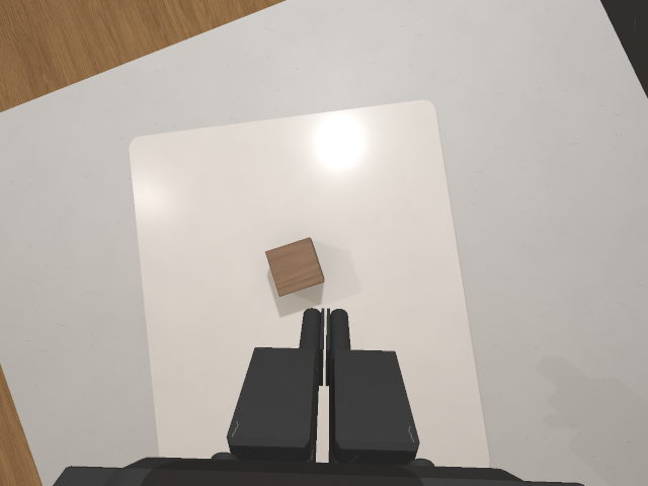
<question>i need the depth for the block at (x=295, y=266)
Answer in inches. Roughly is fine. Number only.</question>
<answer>10</answer>
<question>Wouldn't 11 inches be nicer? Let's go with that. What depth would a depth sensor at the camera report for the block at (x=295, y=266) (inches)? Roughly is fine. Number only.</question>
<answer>10</answer>
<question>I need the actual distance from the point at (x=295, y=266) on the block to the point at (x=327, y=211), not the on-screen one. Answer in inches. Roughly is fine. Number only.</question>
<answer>3</answer>
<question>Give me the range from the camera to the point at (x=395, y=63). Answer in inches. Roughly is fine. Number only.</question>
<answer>13</answer>
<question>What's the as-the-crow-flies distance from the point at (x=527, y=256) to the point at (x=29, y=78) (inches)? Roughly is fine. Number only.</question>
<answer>77</answer>
